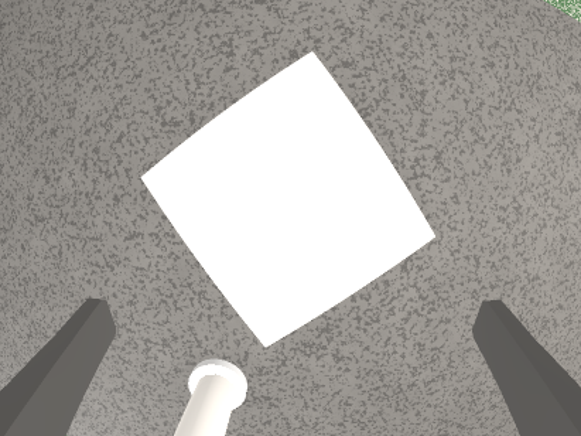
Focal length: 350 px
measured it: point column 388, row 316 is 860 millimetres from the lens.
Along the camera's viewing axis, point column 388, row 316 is 860 millimetres out.
